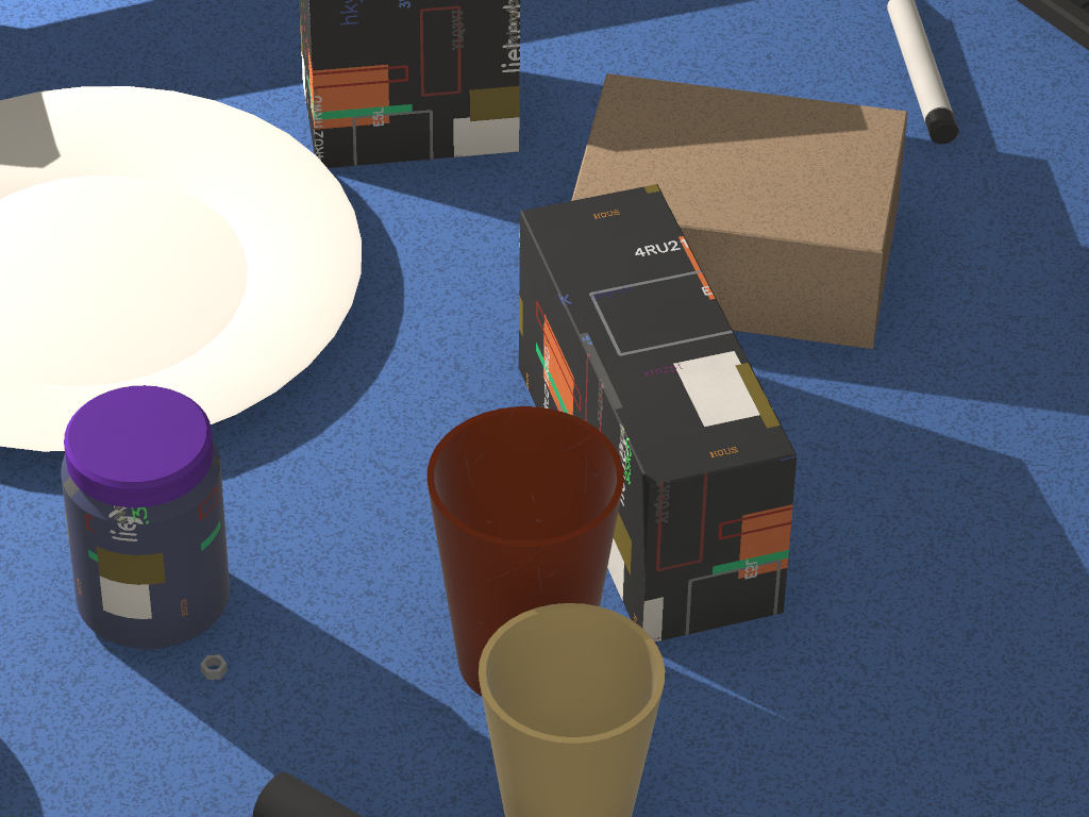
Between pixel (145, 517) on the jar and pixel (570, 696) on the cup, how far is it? Approximately 0.19 m
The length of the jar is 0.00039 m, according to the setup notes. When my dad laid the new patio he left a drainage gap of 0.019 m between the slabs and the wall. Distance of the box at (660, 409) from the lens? Approximately 1.49 m
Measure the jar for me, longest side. About 0.11 m, going by the photo. Is 0.00039 m a typo?
